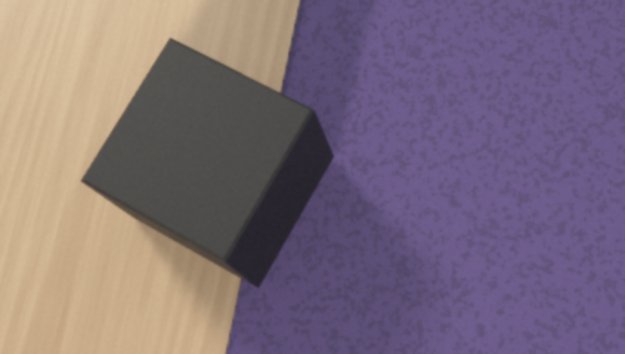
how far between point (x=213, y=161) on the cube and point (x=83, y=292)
4.6 cm
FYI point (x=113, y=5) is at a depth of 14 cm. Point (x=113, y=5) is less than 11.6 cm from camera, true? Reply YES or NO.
NO
